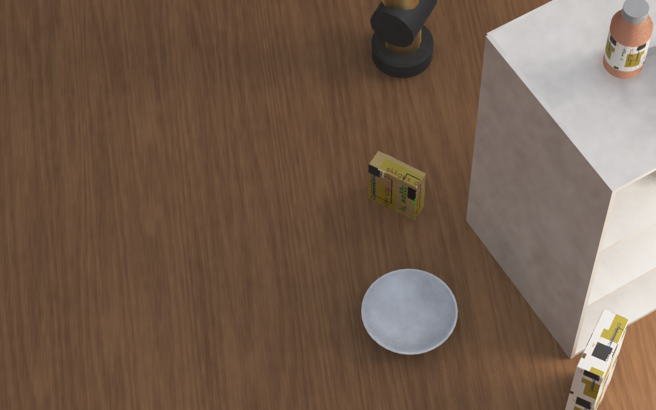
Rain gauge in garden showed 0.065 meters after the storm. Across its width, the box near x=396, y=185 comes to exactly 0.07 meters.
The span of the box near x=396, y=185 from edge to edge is 0.07 meters.
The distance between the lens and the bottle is 1.46 meters.
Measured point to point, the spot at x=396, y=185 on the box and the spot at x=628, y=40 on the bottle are 0.4 meters apart.
